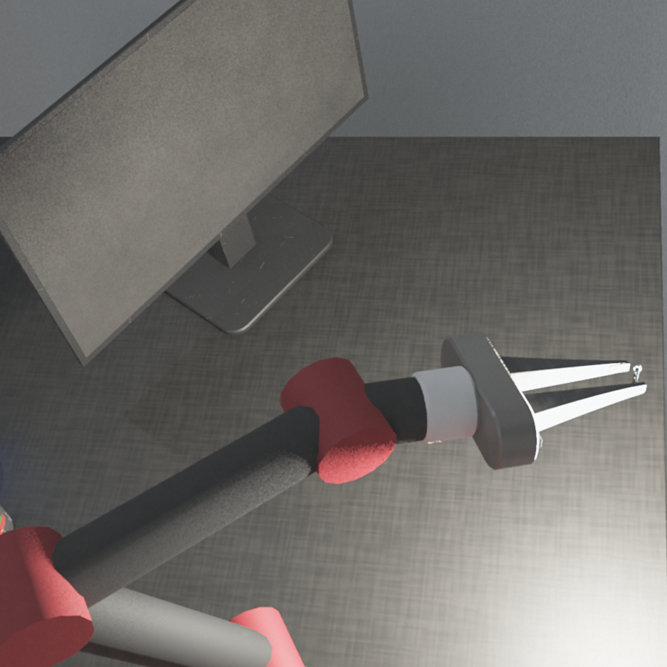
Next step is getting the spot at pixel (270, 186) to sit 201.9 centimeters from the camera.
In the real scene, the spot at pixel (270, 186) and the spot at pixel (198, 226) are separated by 13.6 centimeters, point to point.
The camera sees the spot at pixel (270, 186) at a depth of 155.2 centimeters.
